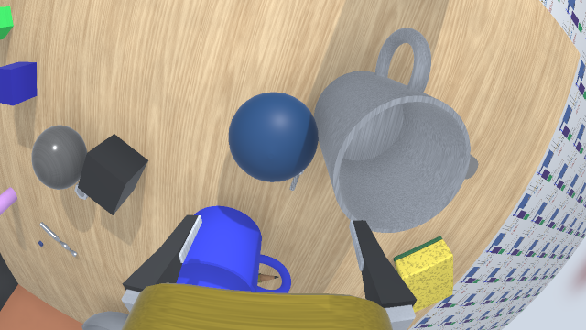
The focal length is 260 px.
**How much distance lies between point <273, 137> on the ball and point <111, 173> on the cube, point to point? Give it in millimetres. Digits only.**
150

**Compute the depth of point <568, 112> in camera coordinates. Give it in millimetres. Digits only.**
1081

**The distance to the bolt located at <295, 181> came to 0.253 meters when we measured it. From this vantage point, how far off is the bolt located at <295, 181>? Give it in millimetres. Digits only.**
253

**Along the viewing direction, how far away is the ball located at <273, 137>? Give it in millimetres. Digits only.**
166

